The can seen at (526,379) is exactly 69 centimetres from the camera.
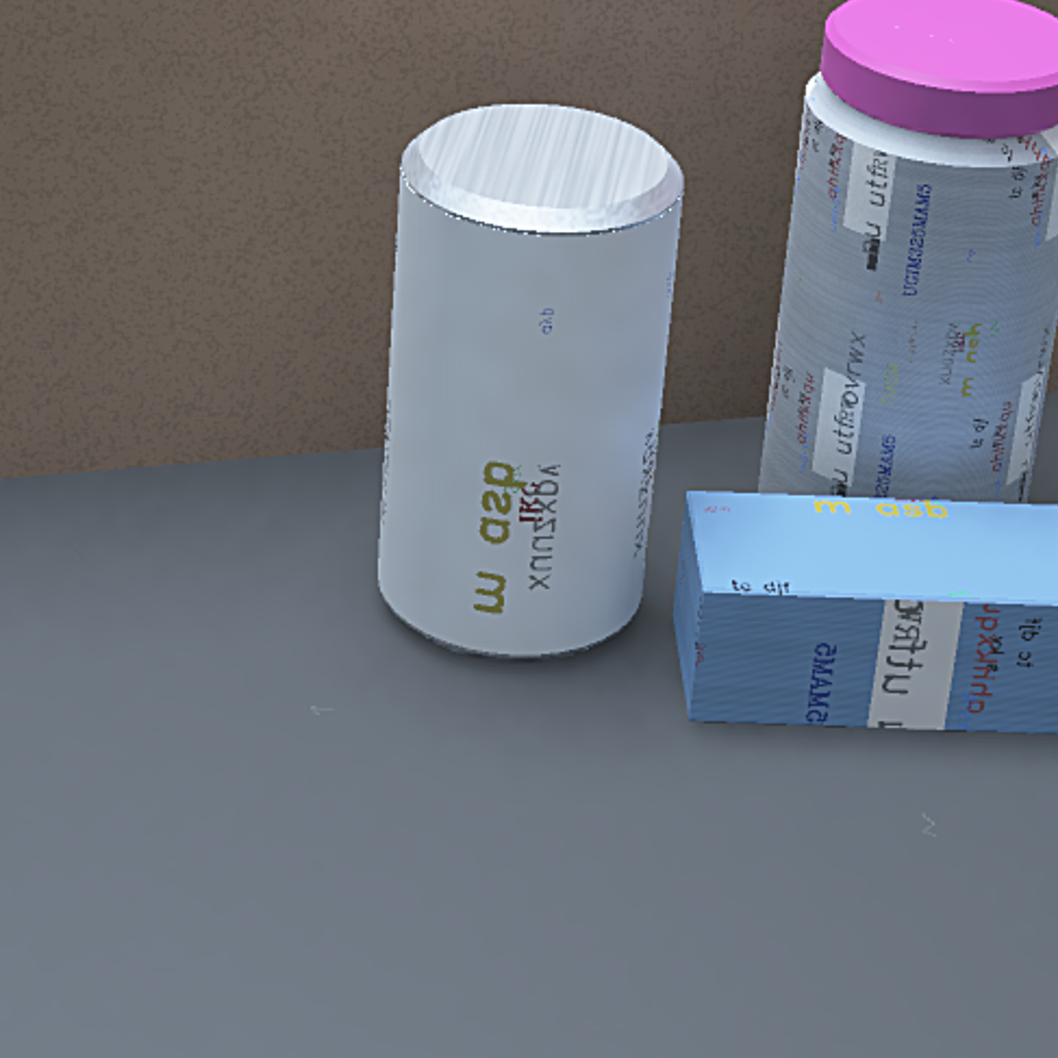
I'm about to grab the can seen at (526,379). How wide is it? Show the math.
Distance = 69.0 cm, as given
Edges: (390, 375), (661, 391)
Size in the image = √((661 - 390)² + (391 - 375)²) = 271 px
Focal length ≈ 2950 px
Physical size = distance × size in the image / focal length = 69.0 × 271 / 2950 = 6.3 cm
